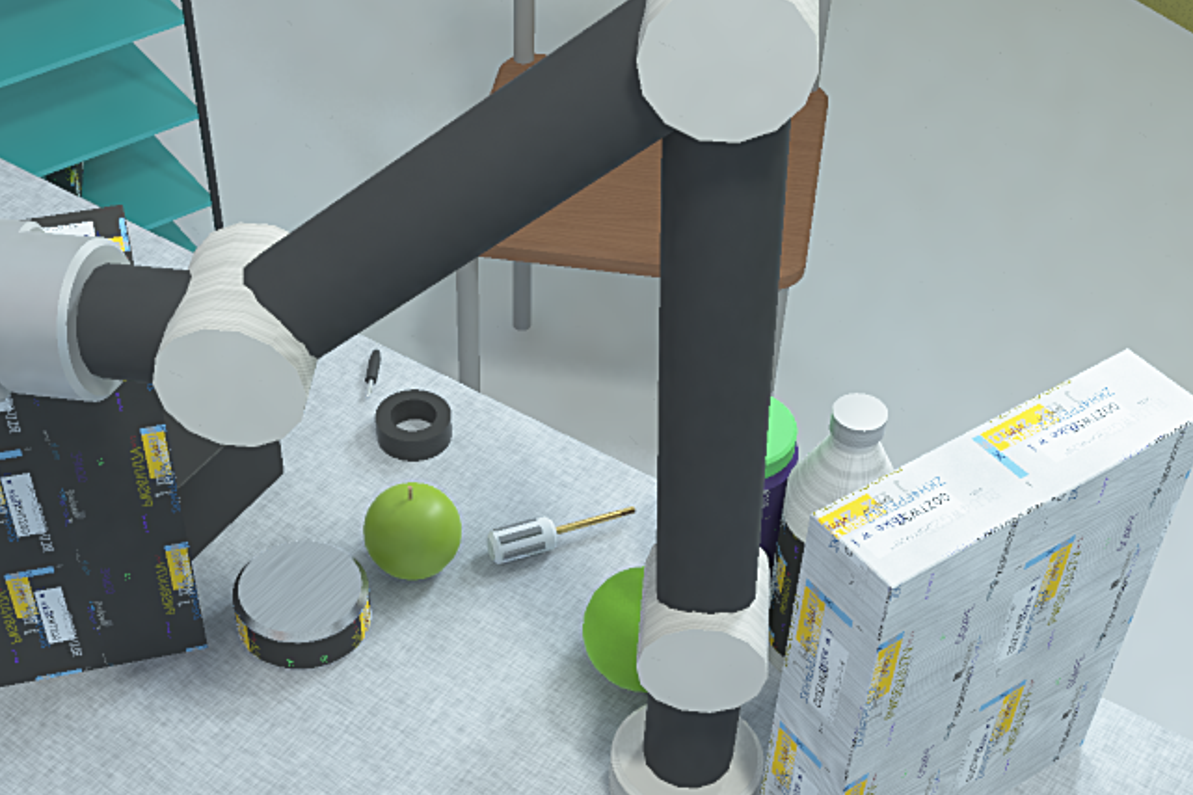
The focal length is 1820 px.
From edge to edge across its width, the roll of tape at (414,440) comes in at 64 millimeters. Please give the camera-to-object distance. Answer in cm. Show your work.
Real size = 6.4 cm, as given
Opposite edges: (376, 425), (451, 425)
Size in pixels = 451 - 376 = 75 px
Depth = focal length * real size / size in pixels = 1820 * 6.4 / 75 = 155.3 cm
